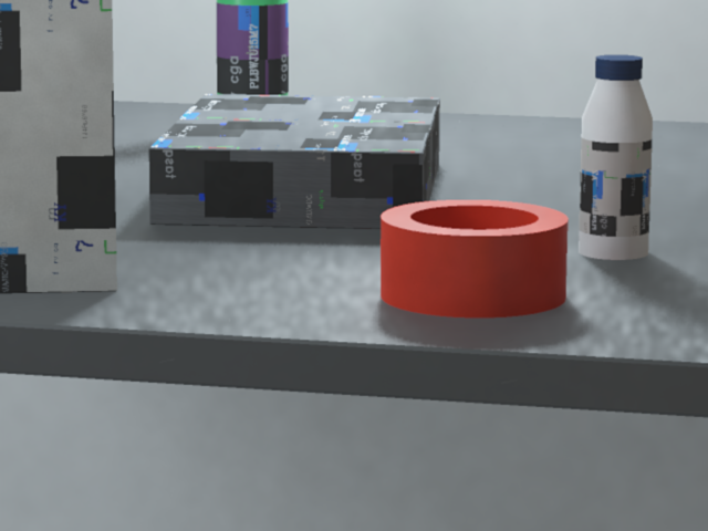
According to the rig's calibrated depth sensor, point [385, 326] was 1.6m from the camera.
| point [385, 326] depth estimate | 1.6m |
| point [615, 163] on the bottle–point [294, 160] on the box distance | 0.28m |
